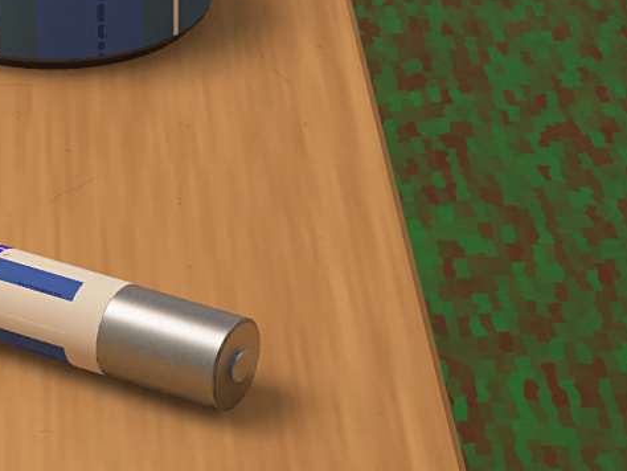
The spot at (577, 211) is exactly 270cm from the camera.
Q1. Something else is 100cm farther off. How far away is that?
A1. 370cm

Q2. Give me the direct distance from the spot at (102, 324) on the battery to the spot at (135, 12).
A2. 16cm

